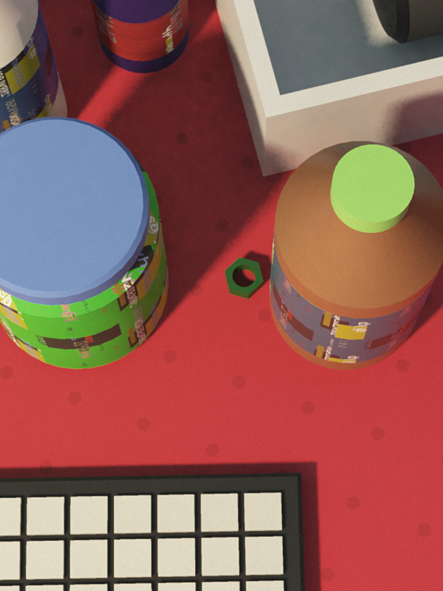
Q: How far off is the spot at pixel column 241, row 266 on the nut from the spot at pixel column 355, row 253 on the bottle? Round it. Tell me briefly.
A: Around 14 centimetres.
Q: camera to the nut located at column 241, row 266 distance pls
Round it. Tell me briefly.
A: Roughly 72 centimetres.
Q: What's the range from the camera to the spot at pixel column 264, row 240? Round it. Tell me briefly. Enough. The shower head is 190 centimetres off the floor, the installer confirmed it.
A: The spot at pixel column 264, row 240 sits about 73 centimetres away.
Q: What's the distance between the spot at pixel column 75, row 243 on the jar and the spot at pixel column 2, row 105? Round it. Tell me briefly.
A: Approximately 9 centimetres.
